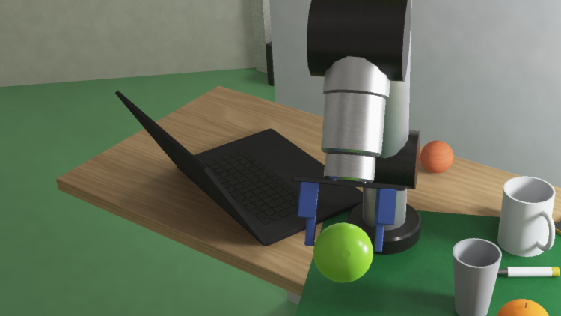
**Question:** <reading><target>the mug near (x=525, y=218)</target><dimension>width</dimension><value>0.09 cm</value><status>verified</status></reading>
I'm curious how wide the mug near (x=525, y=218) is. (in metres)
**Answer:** That 0.09 cm doesn't fit this picture. I'd estimate 0.09 m.

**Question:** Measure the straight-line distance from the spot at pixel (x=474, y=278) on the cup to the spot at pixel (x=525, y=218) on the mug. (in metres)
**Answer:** Close to 0.2 m.

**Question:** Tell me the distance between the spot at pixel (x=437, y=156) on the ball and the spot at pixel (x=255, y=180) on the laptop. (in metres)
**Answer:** They're about 0.36 m apart.

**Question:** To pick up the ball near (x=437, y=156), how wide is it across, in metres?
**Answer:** I'd estimate 0.06 m.

